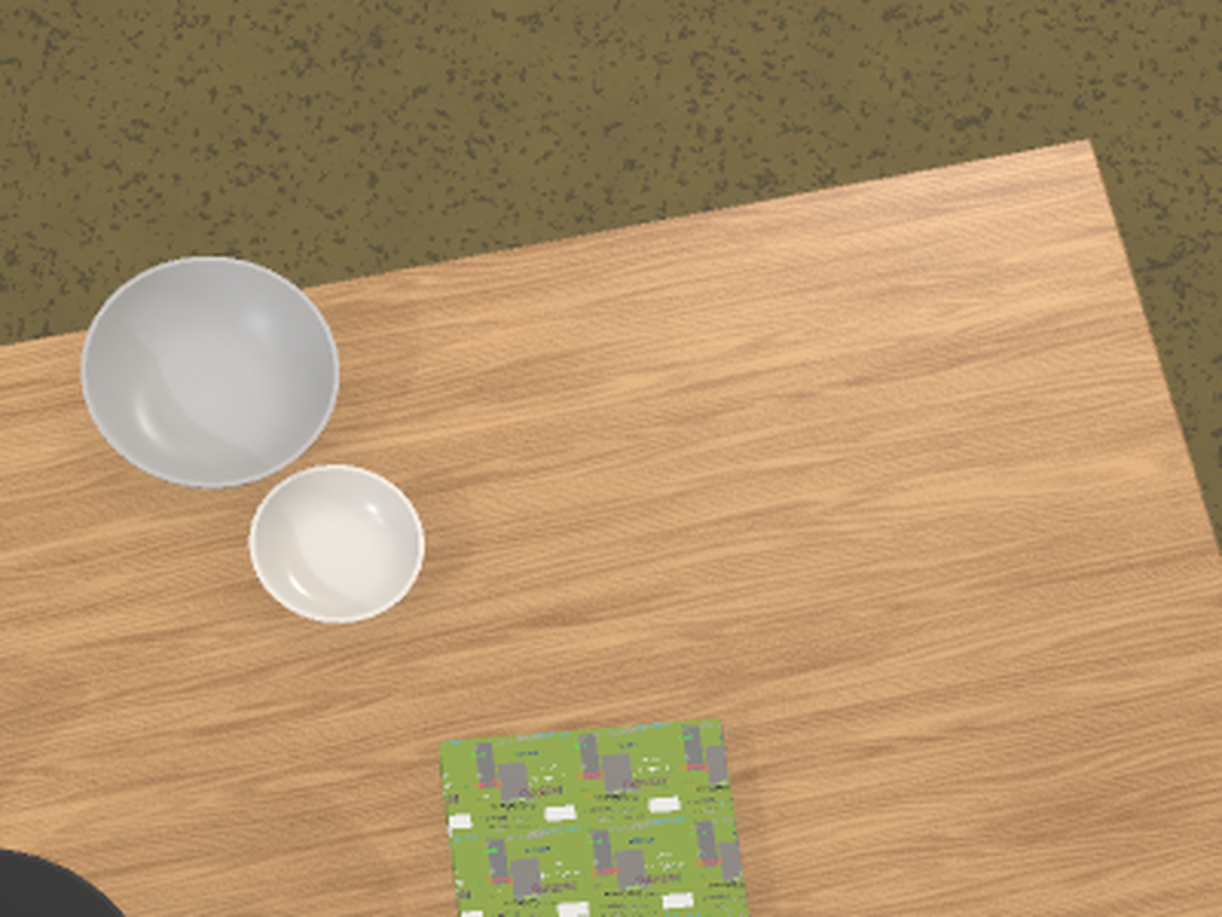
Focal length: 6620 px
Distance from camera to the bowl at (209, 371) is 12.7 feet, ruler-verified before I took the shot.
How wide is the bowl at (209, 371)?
0.5 feet
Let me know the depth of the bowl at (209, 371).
12.7 feet
